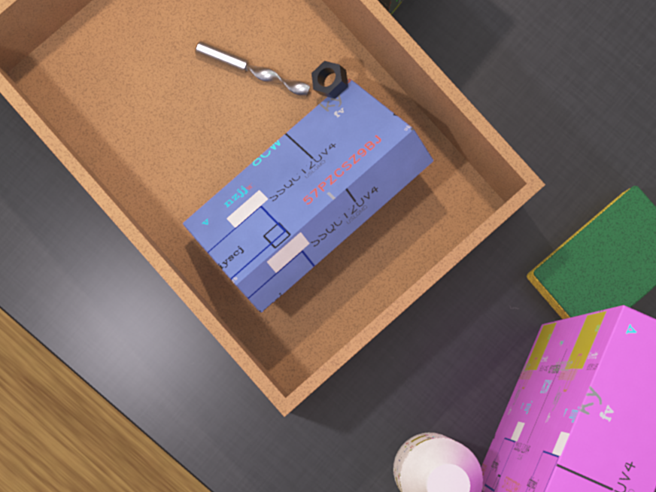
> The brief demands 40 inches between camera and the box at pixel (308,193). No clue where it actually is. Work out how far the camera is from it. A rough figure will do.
41 inches
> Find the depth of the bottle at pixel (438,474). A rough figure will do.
37 inches
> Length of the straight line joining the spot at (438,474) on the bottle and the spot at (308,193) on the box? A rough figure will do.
10 inches
